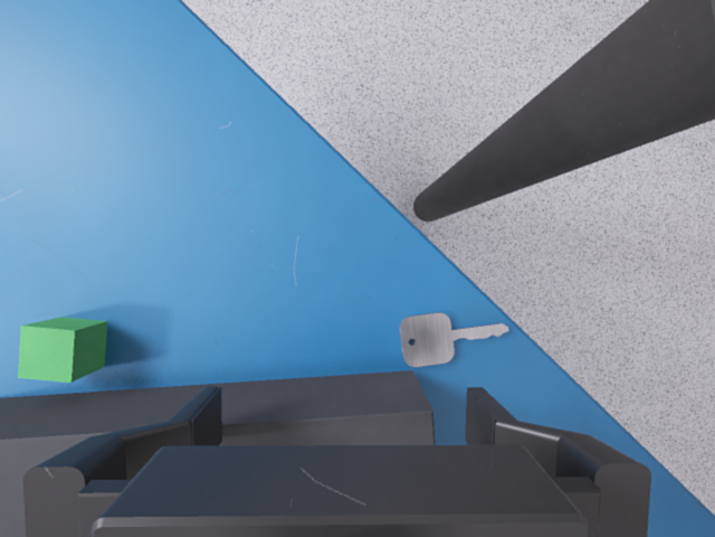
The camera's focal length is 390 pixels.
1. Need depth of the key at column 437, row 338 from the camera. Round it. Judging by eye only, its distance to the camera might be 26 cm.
I'd estimate 21 cm.
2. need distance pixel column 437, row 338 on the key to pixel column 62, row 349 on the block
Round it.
Close to 19 cm.
